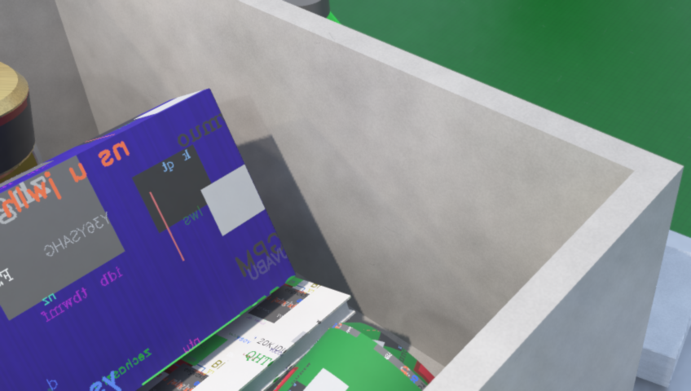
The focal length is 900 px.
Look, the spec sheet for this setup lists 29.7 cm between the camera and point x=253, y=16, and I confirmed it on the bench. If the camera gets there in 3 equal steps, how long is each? 9.9 cm.
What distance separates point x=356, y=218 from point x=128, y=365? 9.5 cm.
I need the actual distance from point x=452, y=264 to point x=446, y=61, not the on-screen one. 122.8 cm.
